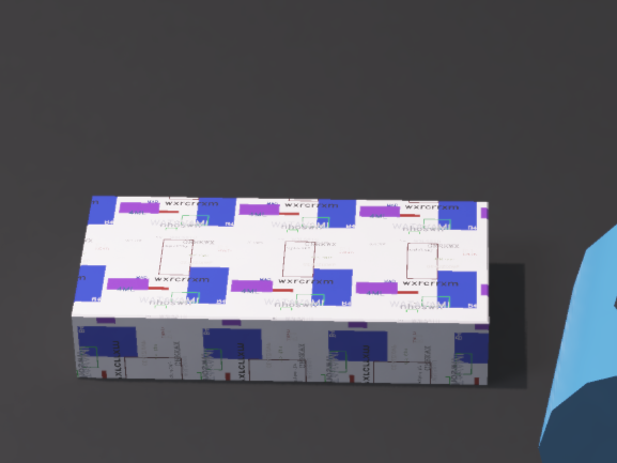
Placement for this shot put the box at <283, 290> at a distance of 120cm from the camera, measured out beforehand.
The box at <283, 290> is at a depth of 120cm.
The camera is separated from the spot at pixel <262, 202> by 125cm.
